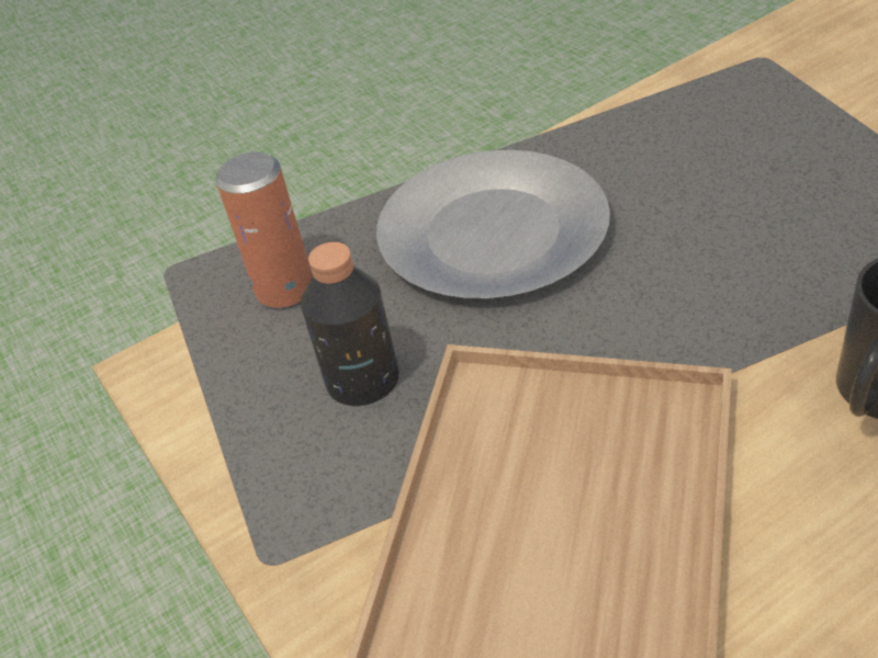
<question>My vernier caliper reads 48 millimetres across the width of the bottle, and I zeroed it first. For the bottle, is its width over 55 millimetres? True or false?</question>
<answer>false</answer>
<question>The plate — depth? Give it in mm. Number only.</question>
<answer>766</answer>
